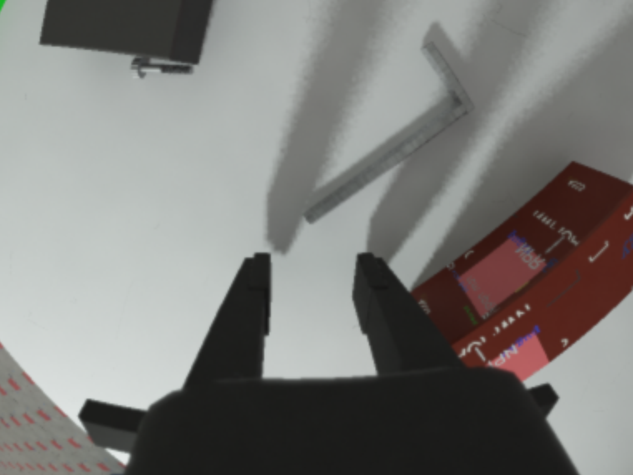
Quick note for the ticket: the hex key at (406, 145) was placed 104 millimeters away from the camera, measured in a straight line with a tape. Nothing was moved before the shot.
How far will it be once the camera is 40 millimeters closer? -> 64 millimeters
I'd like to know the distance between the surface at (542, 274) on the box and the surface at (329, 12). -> 98 millimeters
